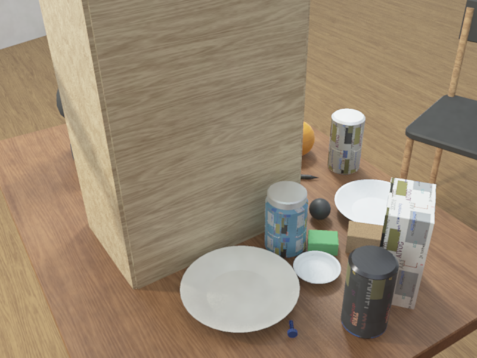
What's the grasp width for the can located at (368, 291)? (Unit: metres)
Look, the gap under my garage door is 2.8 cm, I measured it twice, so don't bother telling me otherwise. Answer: 0.064
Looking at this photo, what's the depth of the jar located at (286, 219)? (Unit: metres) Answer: 0.84
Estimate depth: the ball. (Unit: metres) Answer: 0.951
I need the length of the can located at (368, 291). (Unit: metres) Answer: 0.131
